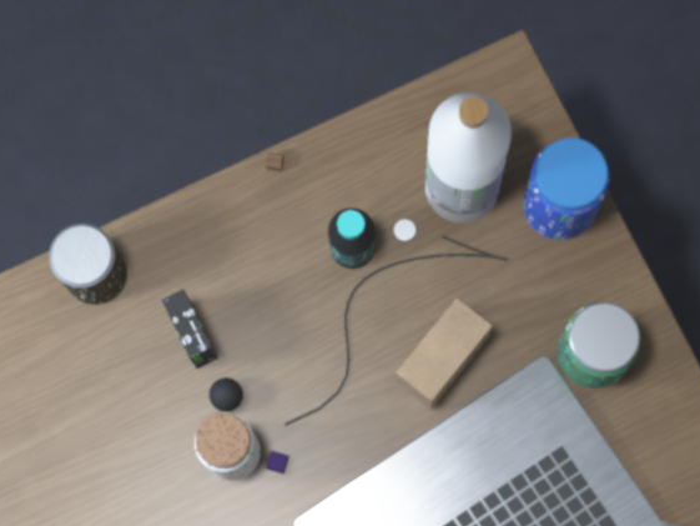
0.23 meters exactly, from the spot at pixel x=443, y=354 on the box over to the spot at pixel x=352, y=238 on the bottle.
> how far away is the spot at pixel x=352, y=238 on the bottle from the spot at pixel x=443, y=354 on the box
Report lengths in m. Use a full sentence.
The straight-line distance between the spot at pixel x=443, y=354 on the box and the spot at pixel x=352, y=238 on the bottle is 0.23 meters.
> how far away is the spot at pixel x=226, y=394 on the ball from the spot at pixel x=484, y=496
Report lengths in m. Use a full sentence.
From the spot at pixel x=226, y=394 on the ball to the spot at pixel x=484, y=496 it is 0.44 meters.
